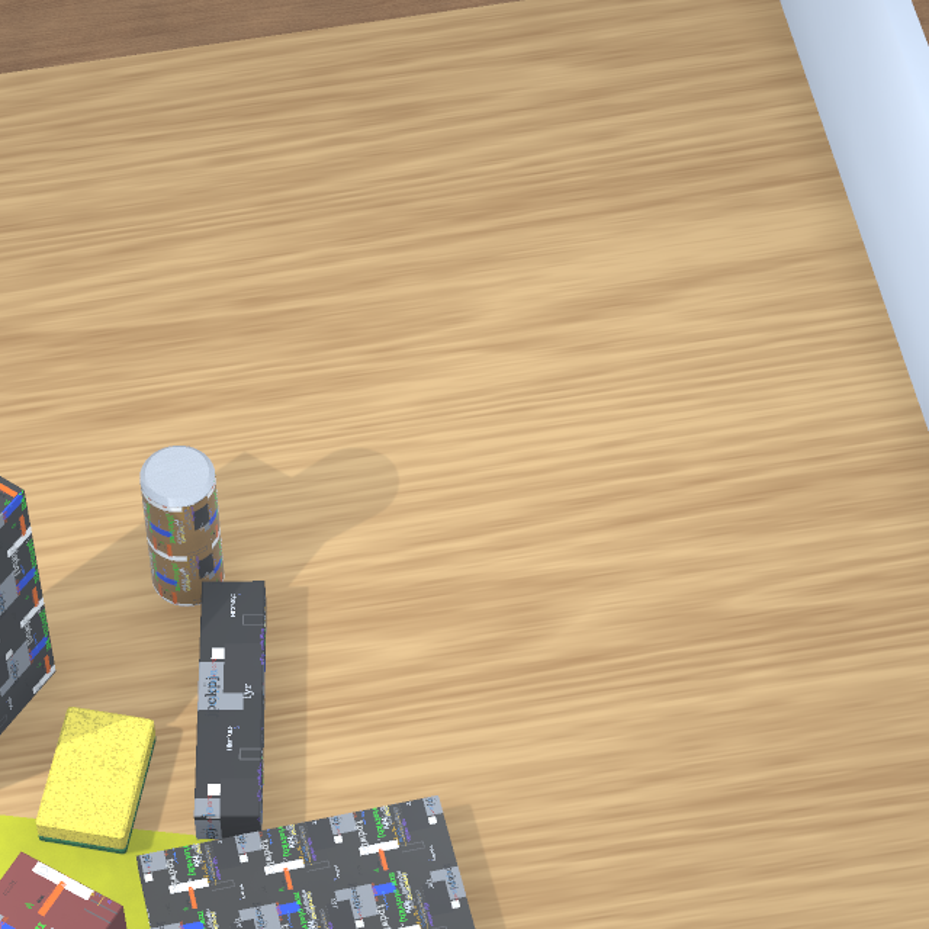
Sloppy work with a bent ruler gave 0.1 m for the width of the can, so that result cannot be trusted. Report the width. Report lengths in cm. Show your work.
Depth ~ 224.3 cm
Edges: (147, 530), (218, 521)
Size in the image = sqrt((218 - 147)**2 + (530 - 521)**2) = 72 px
Focal length ~ 3180 px
Real size = depth * size in the image / focal length = 224.3 * 72 / 3180 = 5.1 cm
